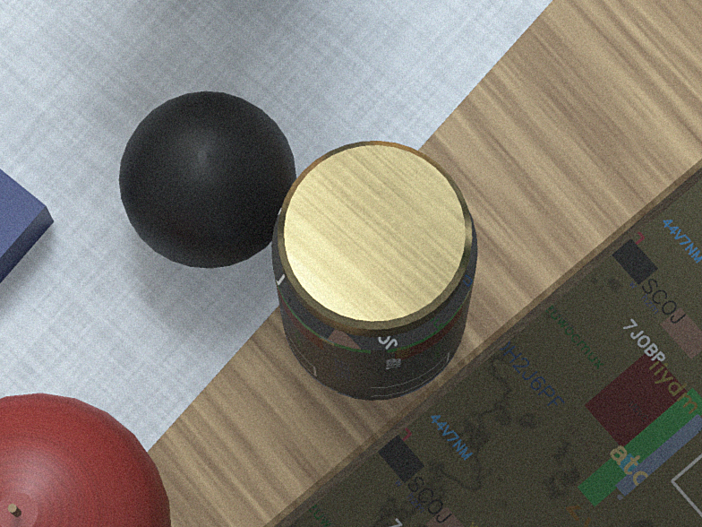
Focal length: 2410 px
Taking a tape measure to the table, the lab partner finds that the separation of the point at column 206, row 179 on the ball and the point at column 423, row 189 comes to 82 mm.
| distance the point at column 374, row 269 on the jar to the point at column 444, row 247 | 20 mm |
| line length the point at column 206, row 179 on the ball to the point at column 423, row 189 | 82 mm |
